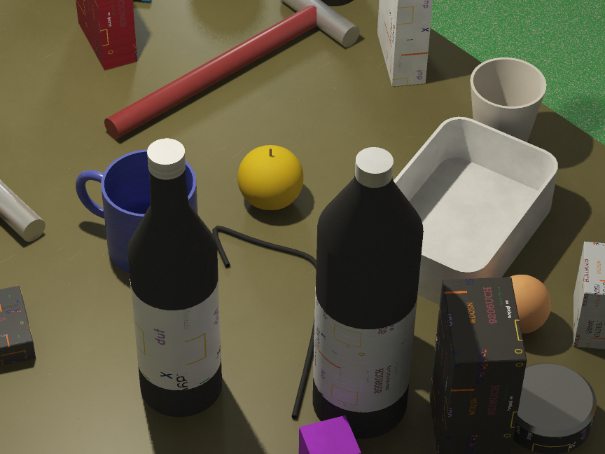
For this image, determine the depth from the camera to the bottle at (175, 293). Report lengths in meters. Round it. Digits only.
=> 1.4
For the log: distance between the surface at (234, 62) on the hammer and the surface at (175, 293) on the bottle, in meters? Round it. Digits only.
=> 0.5
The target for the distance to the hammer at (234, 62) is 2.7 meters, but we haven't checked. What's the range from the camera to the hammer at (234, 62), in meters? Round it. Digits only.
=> 1.9
